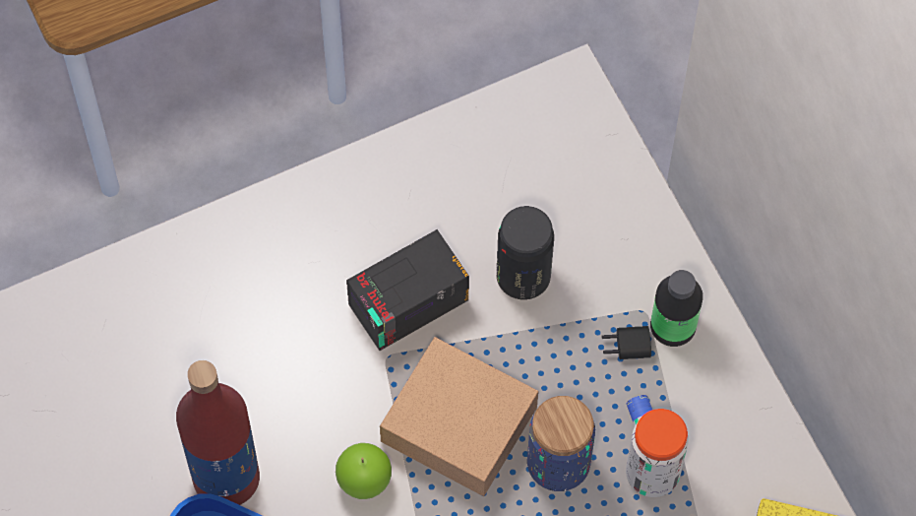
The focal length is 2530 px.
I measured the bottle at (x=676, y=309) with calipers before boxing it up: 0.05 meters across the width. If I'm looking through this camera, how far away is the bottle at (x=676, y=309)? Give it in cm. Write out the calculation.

Actual size = 5.0 cm (from the question)
Endpoints: (653, 303), (700, 312)
Apparent size = √((700 − 653)² + (312 − 303)²) = 48 px
Depth = focal length × actual size ÷ apparent size = 2530 × 5.0 ÷ 48 = 263.5 cm
